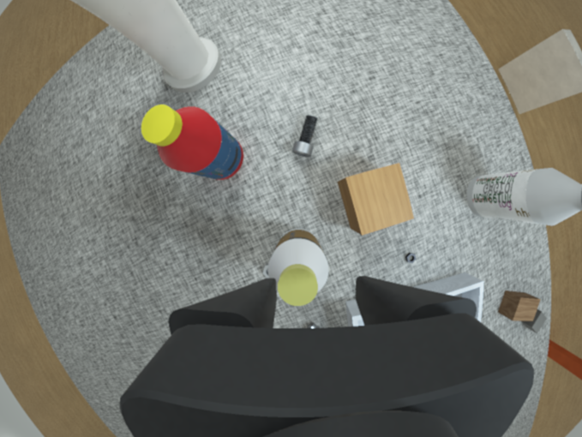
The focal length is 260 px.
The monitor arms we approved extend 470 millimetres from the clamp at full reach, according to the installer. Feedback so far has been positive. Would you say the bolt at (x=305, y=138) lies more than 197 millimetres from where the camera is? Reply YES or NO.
YES
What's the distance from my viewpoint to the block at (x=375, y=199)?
Around 262 millimetres
